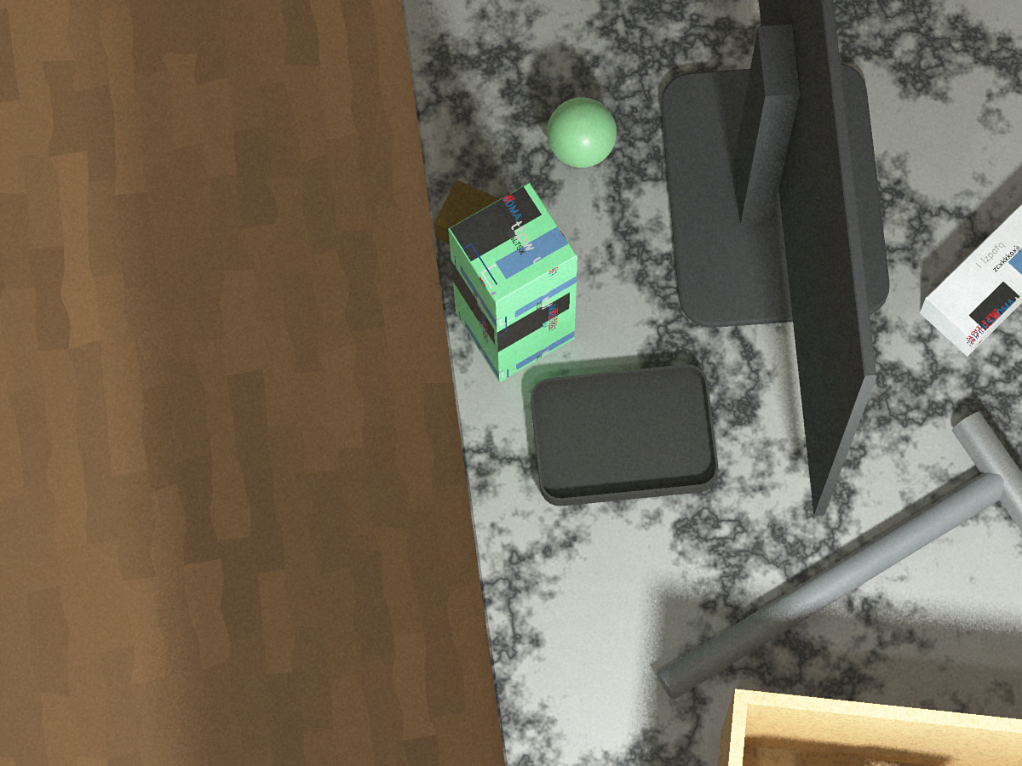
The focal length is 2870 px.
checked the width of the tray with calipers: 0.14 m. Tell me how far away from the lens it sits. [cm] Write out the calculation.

Actual span ~ 14.0 cm (given)
Edges: (534, 444), (712, 426)
Span in the image = sqrt((712 - 534)**2 + (444 - 426)**2) = 179 px
Distance = focal length * actual span / span in the image = 2870 * 14.0 / 179 = 224.5 cm
